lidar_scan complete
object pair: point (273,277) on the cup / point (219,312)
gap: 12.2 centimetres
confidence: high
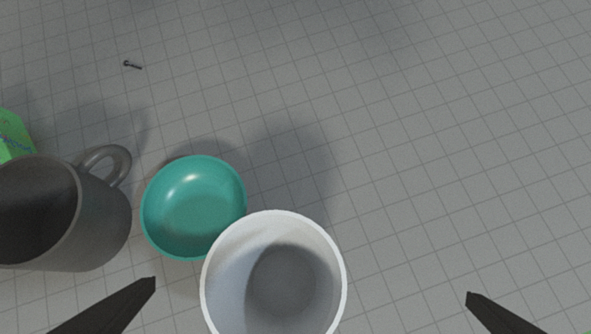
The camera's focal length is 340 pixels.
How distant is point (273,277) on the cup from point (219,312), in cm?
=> 12.2 cm.
